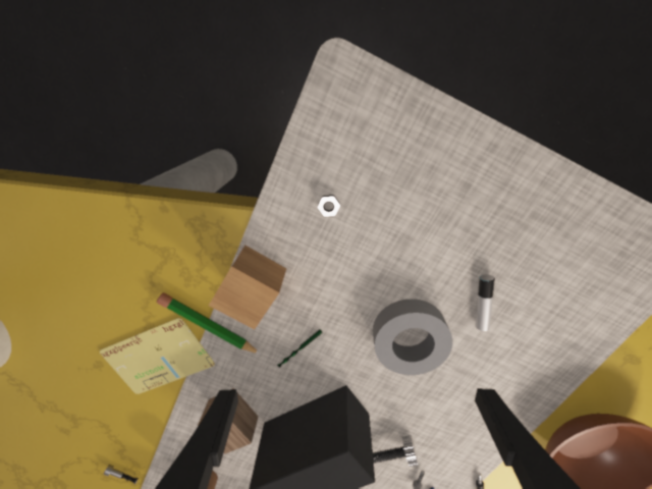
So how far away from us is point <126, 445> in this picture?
35.7 centimeters.
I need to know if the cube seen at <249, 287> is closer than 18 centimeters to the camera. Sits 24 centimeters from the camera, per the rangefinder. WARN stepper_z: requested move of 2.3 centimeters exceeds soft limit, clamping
No.
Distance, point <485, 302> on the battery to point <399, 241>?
7.9 centimeters.
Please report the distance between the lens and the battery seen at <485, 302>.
26.7 centimeters.
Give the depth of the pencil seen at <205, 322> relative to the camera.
28.7 centimeters.
